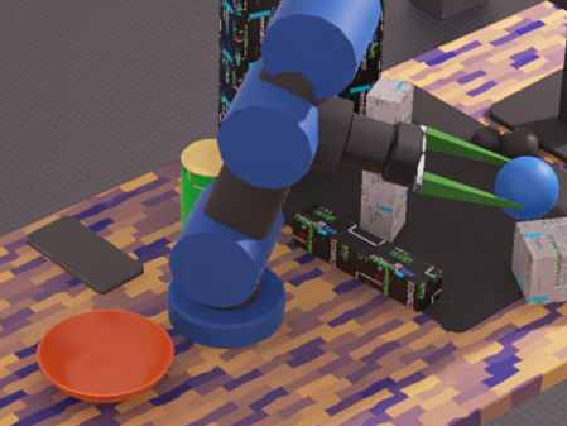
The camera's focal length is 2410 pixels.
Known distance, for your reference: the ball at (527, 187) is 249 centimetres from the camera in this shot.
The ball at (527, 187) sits 249 centimetres from the camera.
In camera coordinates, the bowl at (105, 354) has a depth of 266 centimetres.
